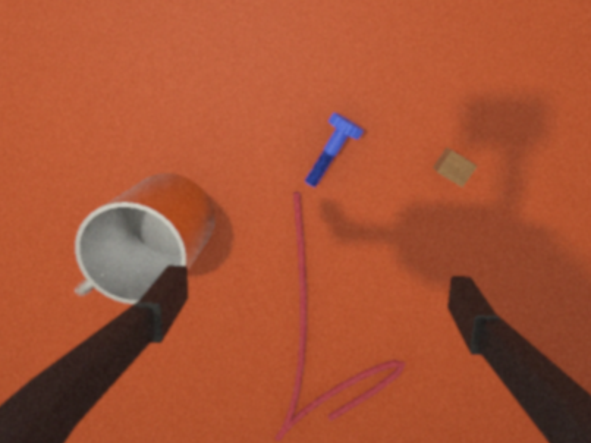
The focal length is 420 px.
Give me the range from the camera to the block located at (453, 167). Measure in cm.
33.9 centimeters
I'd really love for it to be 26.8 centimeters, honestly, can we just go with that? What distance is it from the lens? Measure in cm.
33.9 centimeters
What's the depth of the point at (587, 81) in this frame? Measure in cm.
31.9 centimeters
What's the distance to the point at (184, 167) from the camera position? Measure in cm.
37.4 centimeters
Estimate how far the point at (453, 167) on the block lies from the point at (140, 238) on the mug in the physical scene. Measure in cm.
28.3 centimeters
